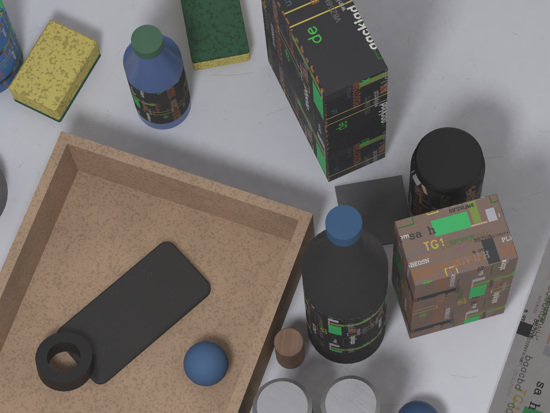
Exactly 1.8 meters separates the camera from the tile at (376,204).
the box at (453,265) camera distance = 1.6 meters.
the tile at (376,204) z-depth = 1.8 meters.
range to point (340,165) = 1.8 meters.
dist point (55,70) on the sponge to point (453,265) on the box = 0.5 meters.
